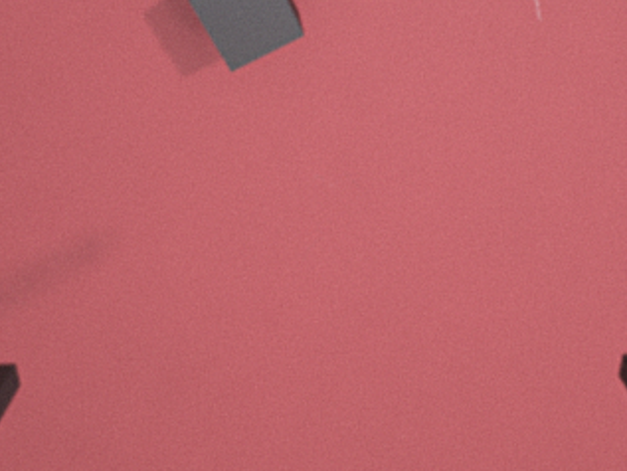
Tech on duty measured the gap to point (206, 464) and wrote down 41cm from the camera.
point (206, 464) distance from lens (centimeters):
41
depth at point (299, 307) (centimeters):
34.6
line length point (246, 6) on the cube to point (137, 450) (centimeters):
27.6
